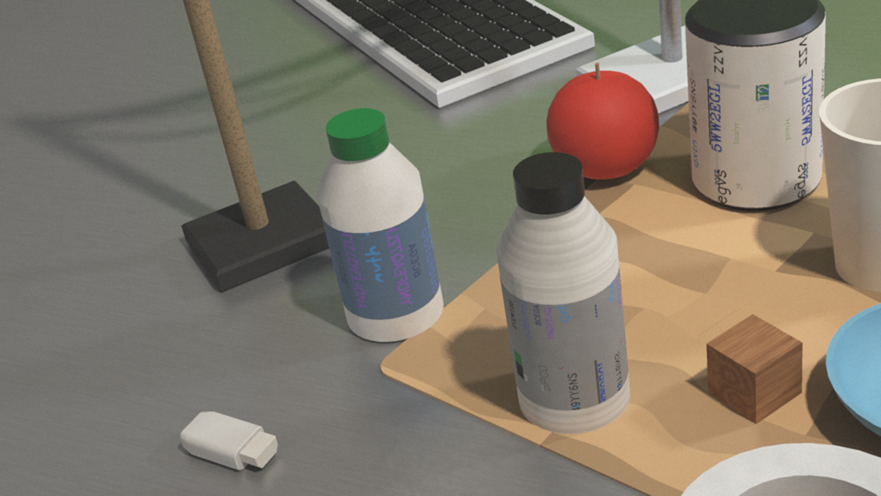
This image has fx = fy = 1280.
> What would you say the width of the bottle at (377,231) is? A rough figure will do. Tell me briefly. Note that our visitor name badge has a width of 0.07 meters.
0.05 meters wide.
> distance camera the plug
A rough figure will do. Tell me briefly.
0.62 meters, roughly.
